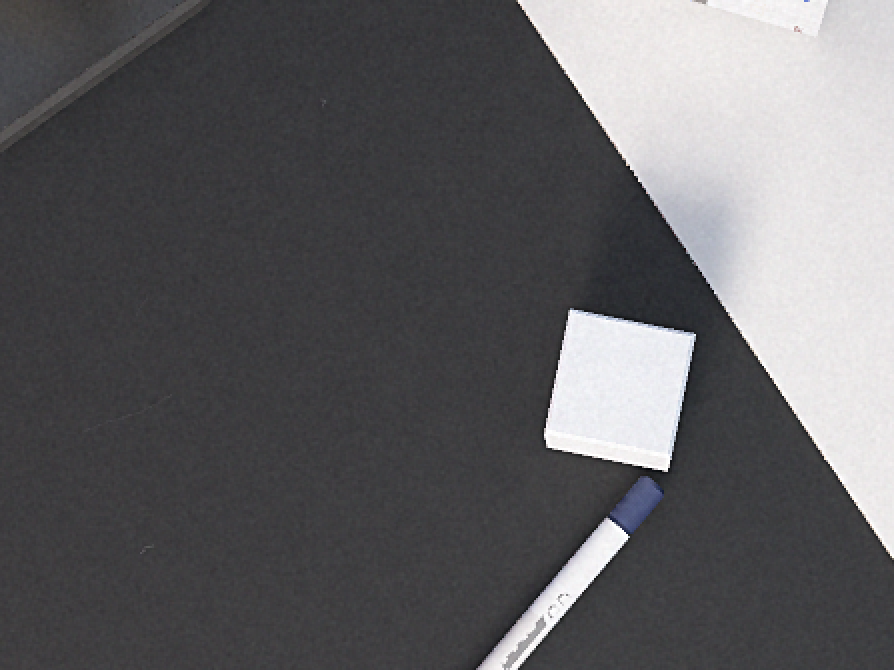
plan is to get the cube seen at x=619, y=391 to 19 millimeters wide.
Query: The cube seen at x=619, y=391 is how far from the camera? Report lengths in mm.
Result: The cube seen at x=619, y=391 is at a depth of 483 millimeters.
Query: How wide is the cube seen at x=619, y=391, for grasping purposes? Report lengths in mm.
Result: Width-wise, the cube seen at x=619, y=391 comes in at 28 millimeters.
